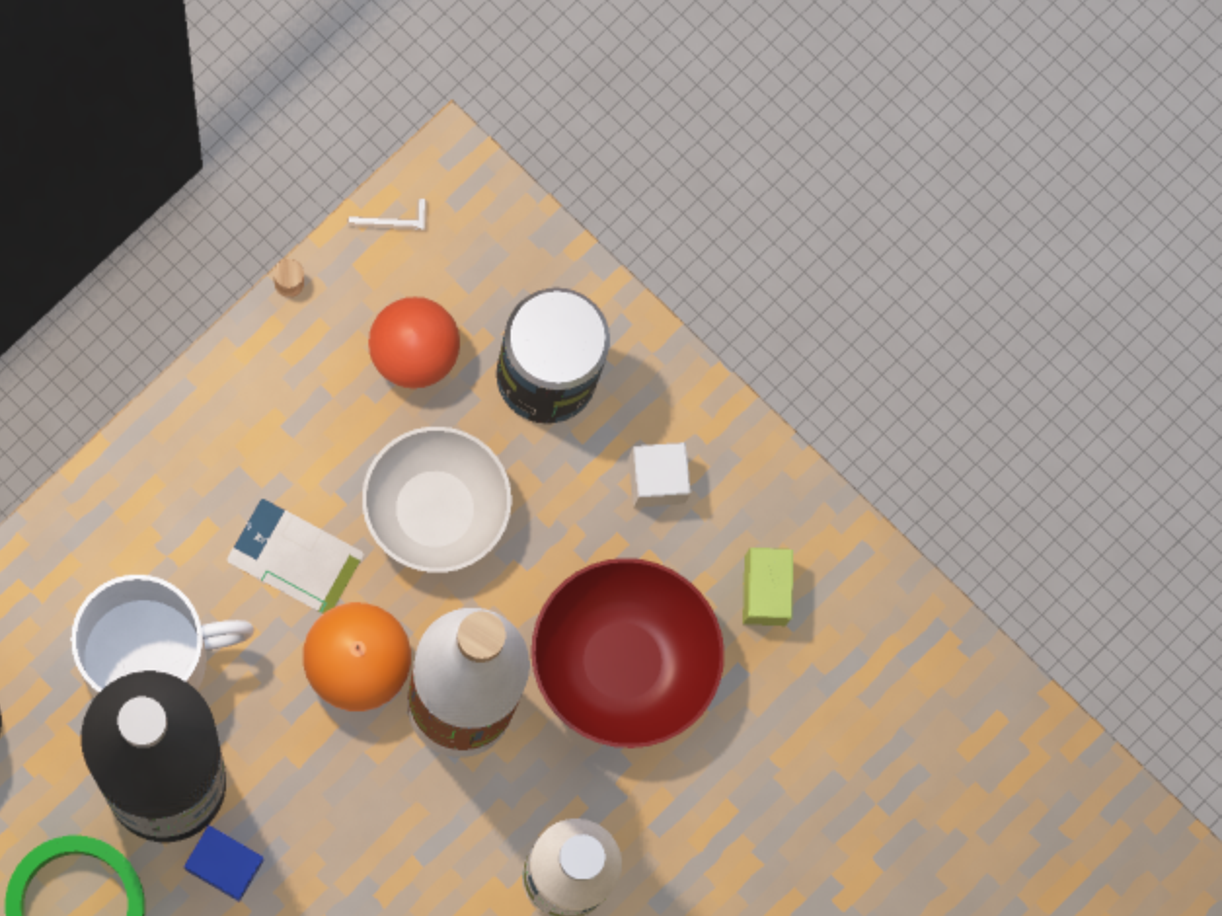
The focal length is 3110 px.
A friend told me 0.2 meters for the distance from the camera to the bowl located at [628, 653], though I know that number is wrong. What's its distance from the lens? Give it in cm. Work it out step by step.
Actual span ≈ 13.6 cm
Opposite edges: (560, 585), (695, 720)
Apparent span = √((695 - 560)² + (720 - 585)²) = 191 px
Distance from the camera = focal length · actual span / apparent span = 3110 · 13.6 / 191 = 221.4 cm
